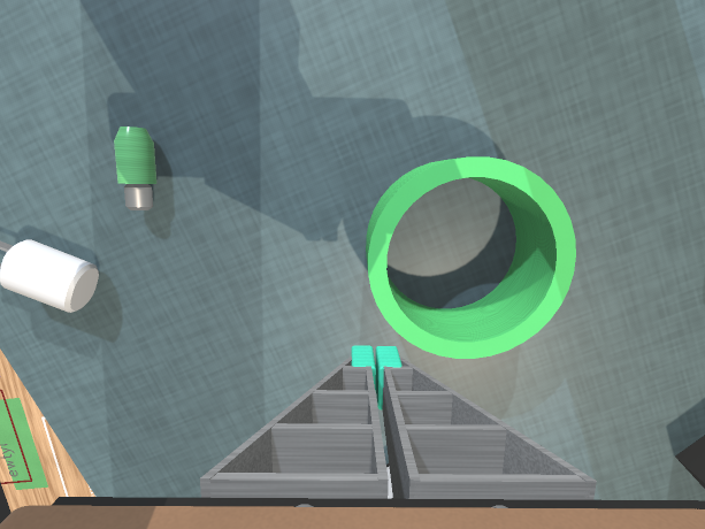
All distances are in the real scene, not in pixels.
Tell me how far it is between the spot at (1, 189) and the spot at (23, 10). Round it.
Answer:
9 cm.
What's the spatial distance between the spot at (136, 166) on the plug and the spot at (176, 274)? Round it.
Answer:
6 cm.
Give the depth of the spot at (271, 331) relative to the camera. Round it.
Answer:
24 cm.
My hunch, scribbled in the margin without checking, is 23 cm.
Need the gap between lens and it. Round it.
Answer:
24 cm.
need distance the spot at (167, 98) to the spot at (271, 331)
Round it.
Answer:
14 cm.
